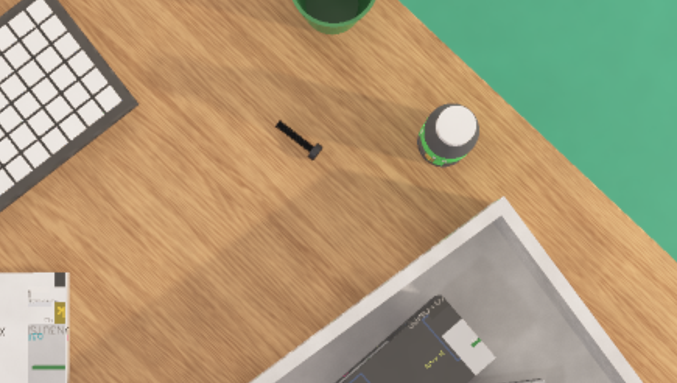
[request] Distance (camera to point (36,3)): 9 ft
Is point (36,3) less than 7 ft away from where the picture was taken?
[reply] no
